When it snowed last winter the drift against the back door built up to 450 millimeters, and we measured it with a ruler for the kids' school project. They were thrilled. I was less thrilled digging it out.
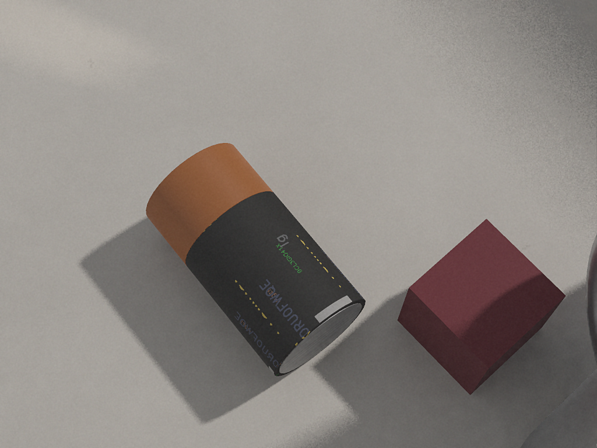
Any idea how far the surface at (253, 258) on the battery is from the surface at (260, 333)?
Roughly 21 millimeters

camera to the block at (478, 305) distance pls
Roughly 319 millimeters

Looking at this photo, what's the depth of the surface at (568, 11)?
Roughly 390 millimeters

